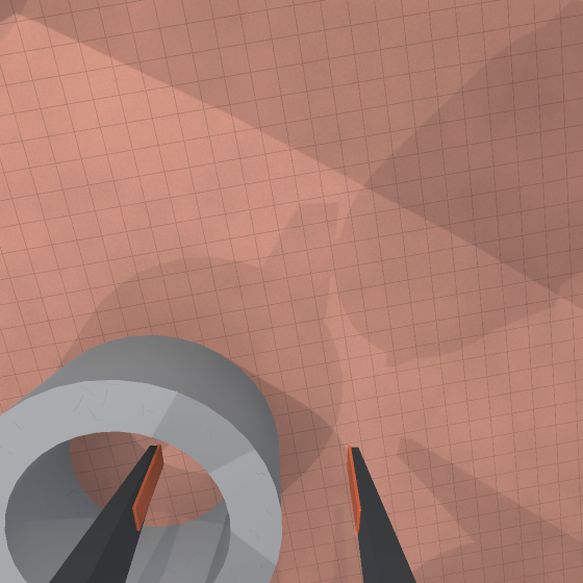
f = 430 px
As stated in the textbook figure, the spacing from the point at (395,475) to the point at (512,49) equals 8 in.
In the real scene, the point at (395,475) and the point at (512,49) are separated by 8 in, point to point.
